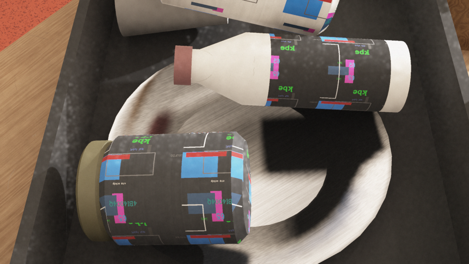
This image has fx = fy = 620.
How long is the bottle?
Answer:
17.6 cm
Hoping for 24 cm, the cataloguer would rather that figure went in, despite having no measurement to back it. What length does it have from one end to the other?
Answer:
17.6 cm
